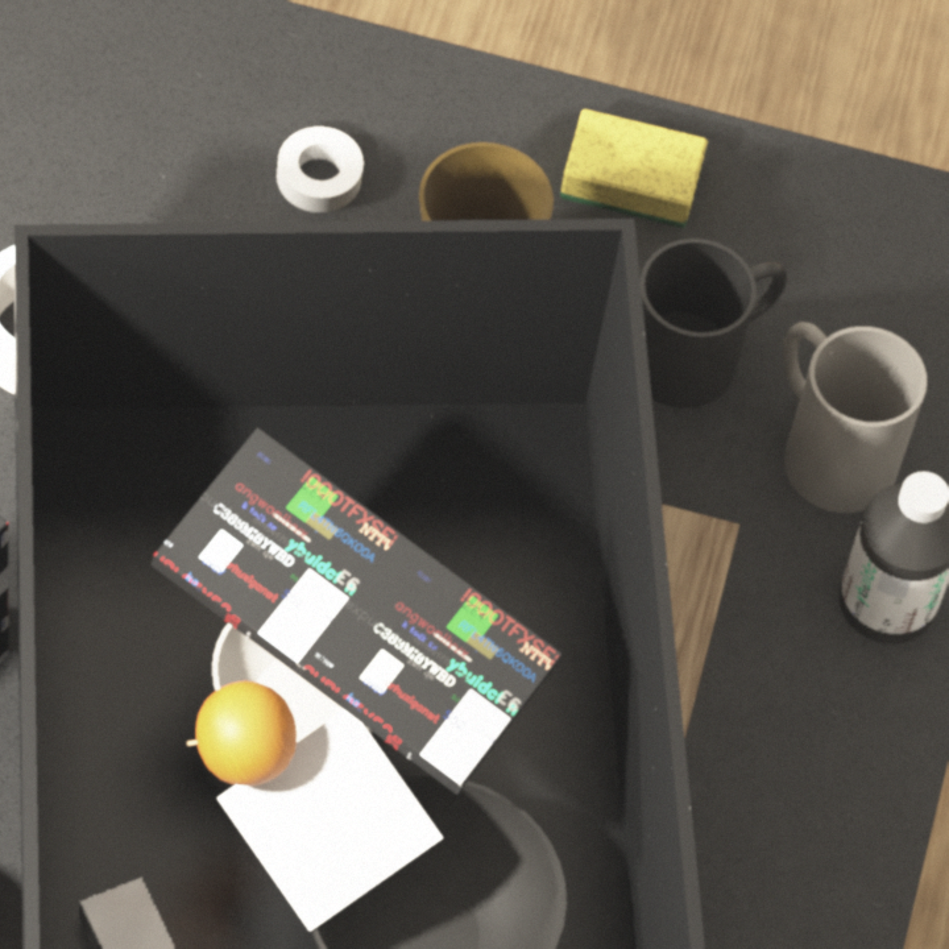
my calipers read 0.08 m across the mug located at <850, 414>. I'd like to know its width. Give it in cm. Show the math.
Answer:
Actual span = 8.0 cm (as stated)
No estimate is needed, so the answer is 8.0 cm.
